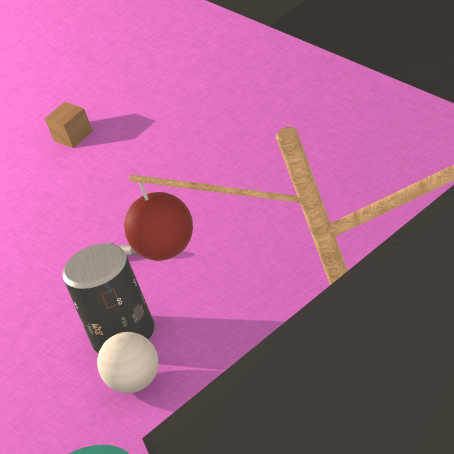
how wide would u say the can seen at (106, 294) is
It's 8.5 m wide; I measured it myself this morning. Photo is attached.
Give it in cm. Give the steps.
8.5 m can't be right, so I'll go by the picture.
Depth ≈ 351.9 cm
Opposite edges: (77, 310), (138, 284)
Size in the image = sqrt((138 - 77)^2 + (310 - 284)^2) = 66 px
Focal length ≈ 3200 px
Real size = depth * size in the image / focal length = 351.9 * 66 / 3200 = 7.3 cm
